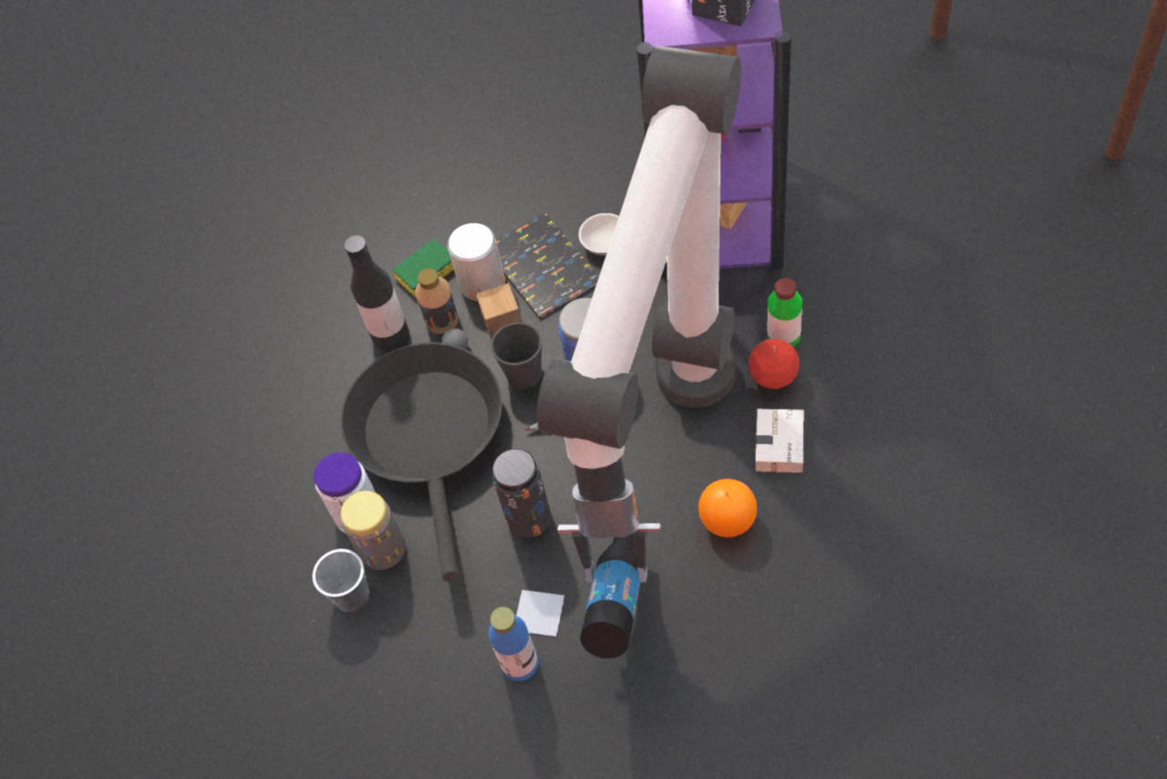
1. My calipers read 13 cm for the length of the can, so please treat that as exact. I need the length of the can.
13 cm
